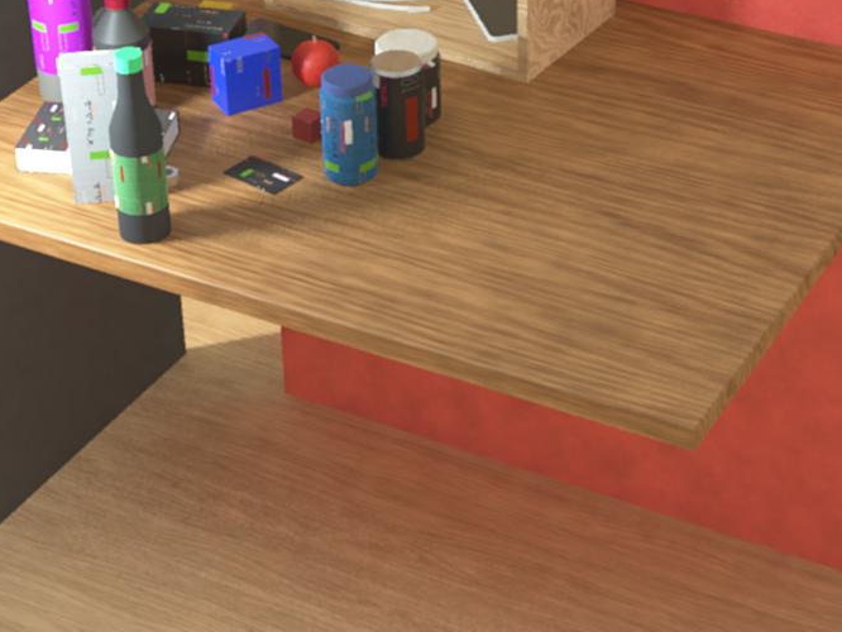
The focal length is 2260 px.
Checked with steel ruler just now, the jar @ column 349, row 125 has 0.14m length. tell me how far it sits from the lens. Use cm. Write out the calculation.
Real size ≈ 14.0 cm (given)
Edge pixels: (346, 64), (352, 185)
Size in pixels = √((352 − 346)² + (185 − 64)²) = 121 px
Depth = focal length × real size ÷ size in pixels = 2260 × 14.0 ÷ 121 = 261.5 cm
